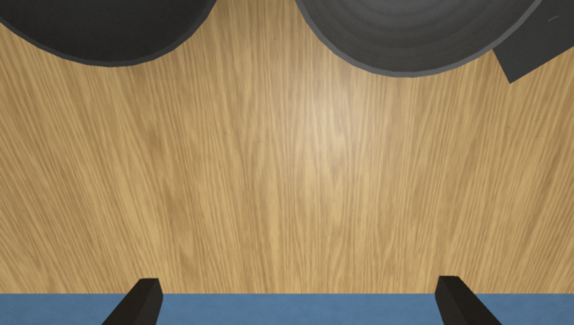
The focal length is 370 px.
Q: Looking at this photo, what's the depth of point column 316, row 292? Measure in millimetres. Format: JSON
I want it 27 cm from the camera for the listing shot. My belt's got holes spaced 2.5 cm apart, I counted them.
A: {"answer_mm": 344}
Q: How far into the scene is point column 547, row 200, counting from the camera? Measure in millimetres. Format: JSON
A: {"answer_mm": 285}
